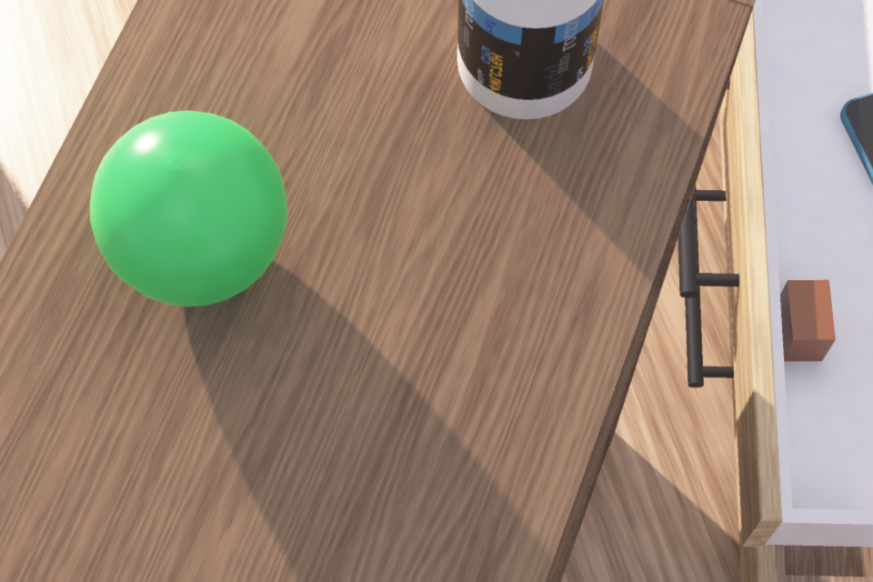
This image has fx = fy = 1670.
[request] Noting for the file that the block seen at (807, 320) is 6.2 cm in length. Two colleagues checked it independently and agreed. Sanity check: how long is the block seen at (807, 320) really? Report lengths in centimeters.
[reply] 6.2 cm
